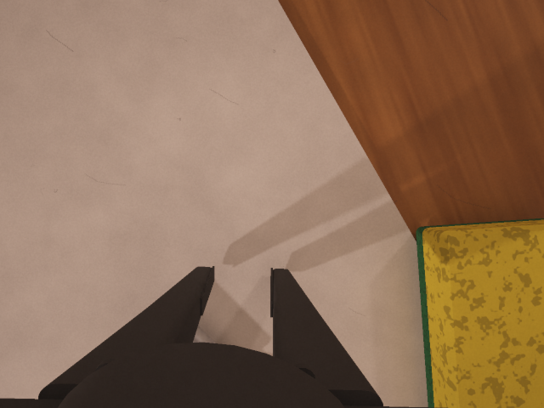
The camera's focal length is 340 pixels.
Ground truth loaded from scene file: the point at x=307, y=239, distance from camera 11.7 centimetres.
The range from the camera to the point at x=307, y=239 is 11.7 centimetres.
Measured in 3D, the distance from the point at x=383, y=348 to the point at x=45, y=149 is 13.7 centimetres.
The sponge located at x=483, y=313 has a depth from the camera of 9.6 centimetres.
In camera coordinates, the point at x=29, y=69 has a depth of 12 centimetres.
